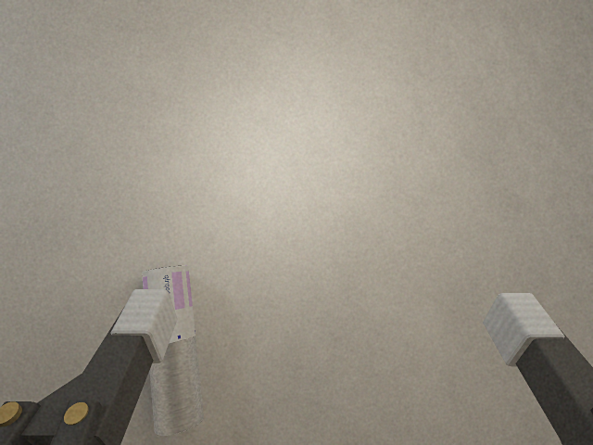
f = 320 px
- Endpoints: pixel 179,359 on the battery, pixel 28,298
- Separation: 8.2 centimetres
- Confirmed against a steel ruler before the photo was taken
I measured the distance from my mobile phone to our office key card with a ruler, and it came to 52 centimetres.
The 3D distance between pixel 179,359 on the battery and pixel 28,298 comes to 8.2 centimetres.
